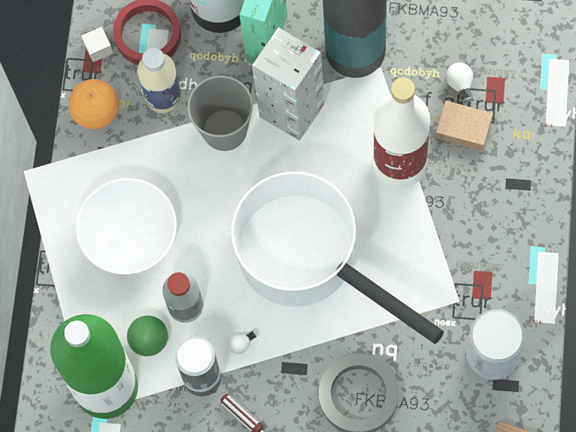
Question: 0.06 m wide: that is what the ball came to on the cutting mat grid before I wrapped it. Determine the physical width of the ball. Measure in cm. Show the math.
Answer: Physical size = 6.0 cm (your figure)
No estimate is needed, so the answer is 6.0 cm.
